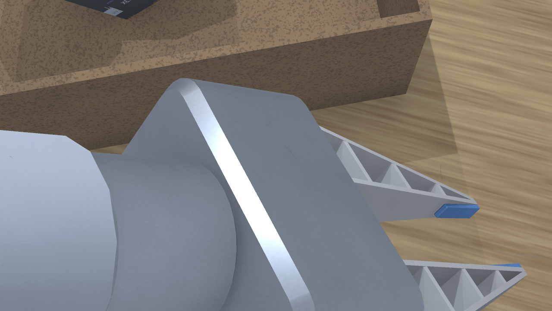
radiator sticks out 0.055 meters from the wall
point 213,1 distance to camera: 0.585 meters
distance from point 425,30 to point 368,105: 0.108 meters
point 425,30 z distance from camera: 0.464 meters
